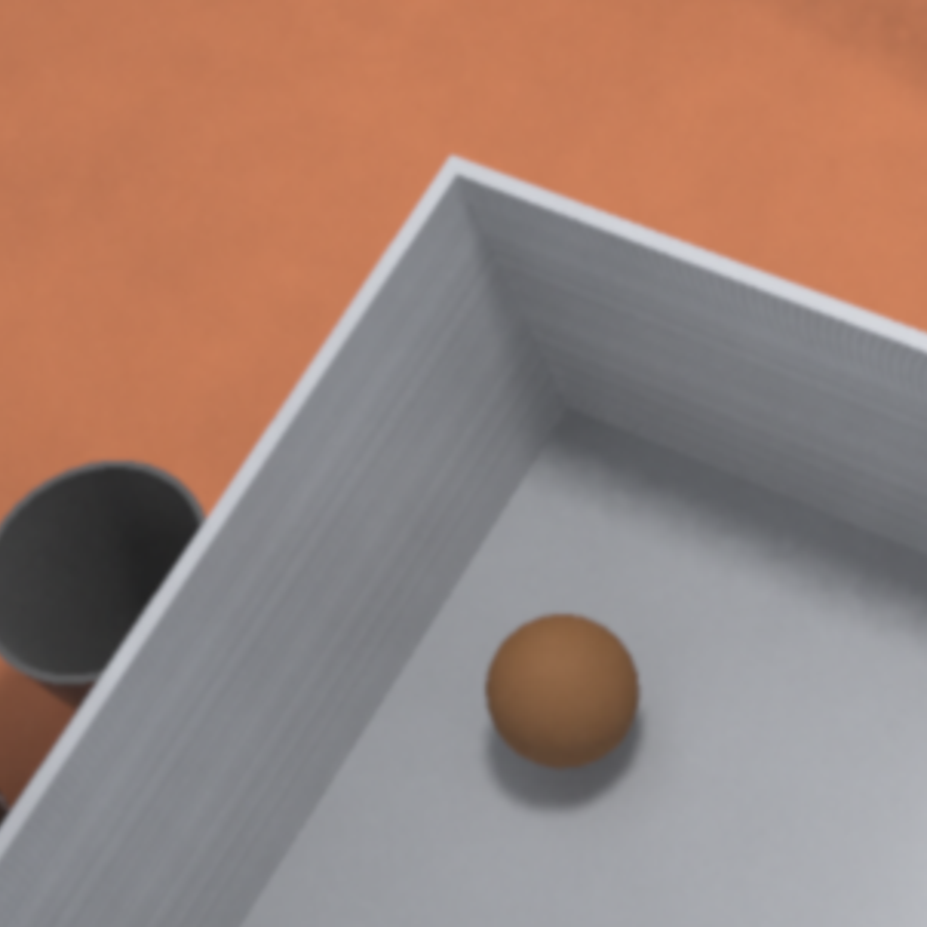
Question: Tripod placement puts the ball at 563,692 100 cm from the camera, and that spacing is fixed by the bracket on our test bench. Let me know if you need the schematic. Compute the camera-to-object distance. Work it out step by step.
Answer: Distance from the camera ≈ 100.0 cm (as stated)
Answer: 100.0 cm
